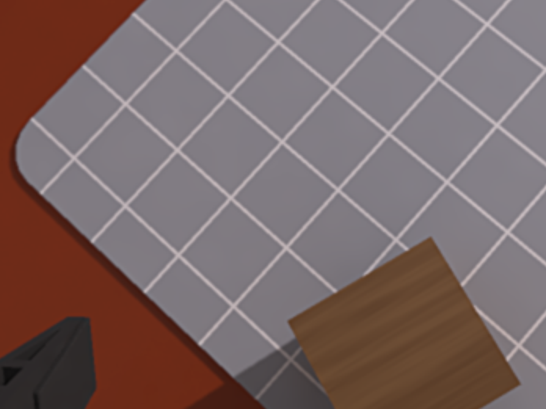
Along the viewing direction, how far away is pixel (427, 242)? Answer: 15.7 cm, roughly.
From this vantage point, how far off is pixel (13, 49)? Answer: Looks like 21.9 cm.
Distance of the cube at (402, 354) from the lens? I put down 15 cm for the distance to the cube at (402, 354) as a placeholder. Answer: Depth: 15.4 cm.
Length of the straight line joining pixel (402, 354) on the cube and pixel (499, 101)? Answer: About 7.2 cm.
